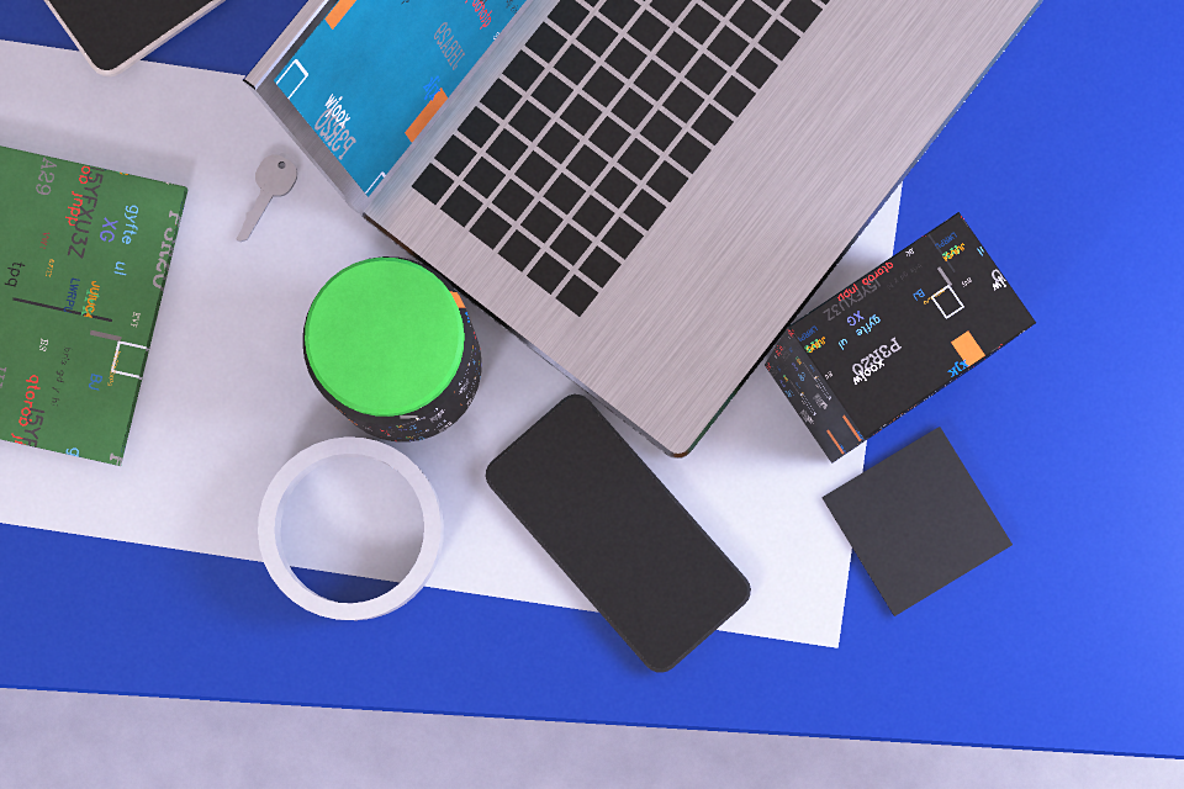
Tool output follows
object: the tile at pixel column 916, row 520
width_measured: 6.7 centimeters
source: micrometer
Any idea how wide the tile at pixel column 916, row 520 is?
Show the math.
Real span = 6.7 cm, as given
No estimate is needed, so the answer is 6.7 cm.
